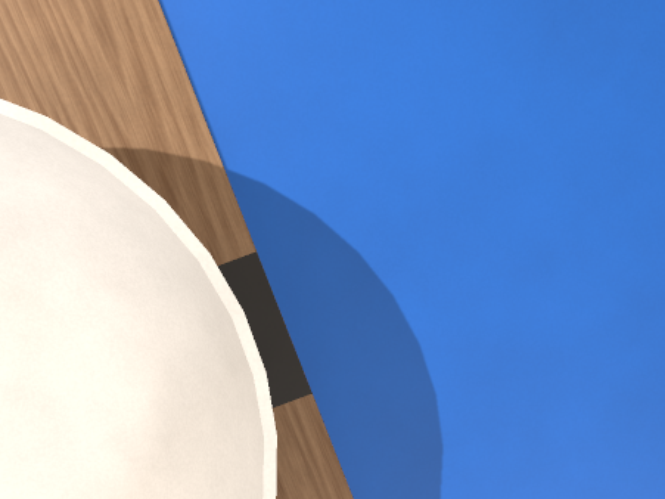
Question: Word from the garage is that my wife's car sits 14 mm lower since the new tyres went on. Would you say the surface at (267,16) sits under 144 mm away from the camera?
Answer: no

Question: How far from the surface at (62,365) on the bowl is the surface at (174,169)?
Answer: Around 62 mm.

